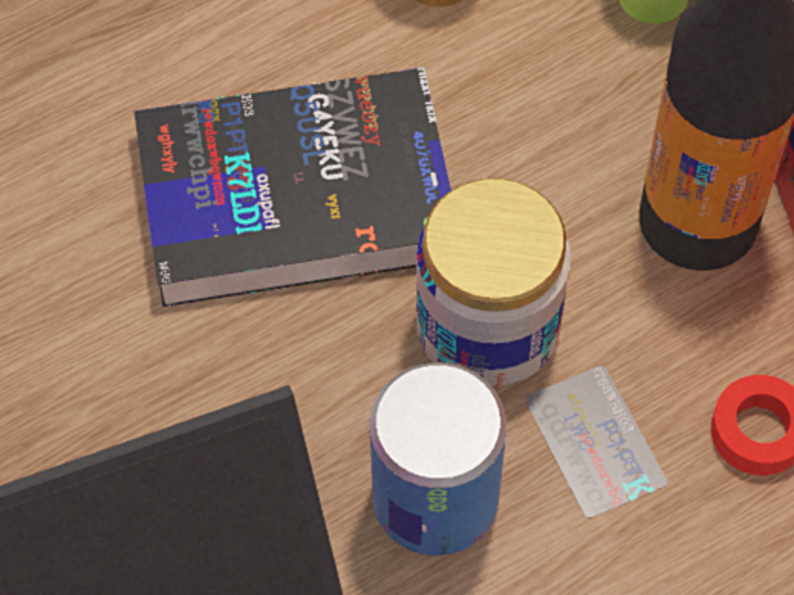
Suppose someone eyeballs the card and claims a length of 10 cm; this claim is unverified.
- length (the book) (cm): 19
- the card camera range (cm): 117
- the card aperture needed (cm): 5
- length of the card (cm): 8
